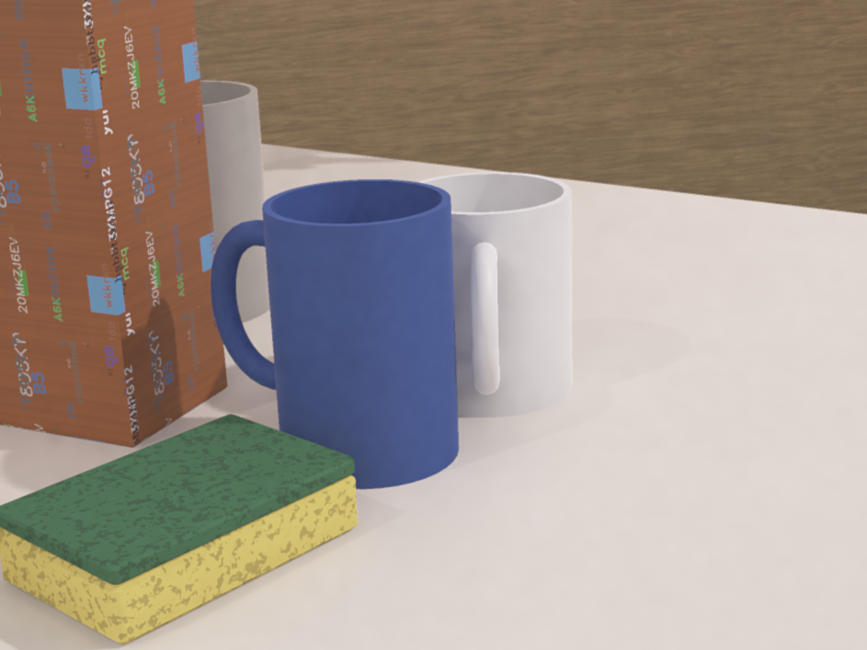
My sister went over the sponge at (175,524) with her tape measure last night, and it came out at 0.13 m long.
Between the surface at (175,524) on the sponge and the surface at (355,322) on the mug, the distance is 0.12 m.
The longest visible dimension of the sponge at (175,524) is 0.13 m.
